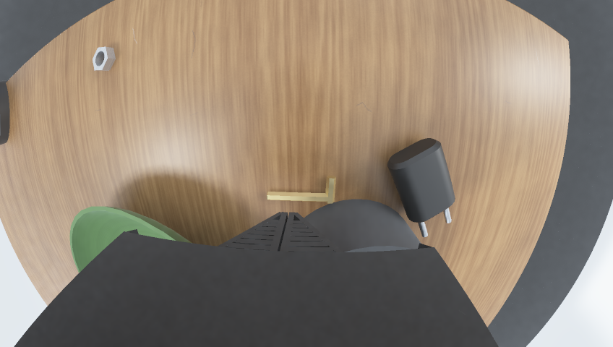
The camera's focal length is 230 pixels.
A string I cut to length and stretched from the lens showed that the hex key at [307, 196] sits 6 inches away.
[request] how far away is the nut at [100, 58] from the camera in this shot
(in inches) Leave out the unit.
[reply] 4.6
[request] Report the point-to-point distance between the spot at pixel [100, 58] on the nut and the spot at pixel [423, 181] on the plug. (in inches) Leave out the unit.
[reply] 10.1
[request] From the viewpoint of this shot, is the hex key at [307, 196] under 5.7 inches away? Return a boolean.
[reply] False
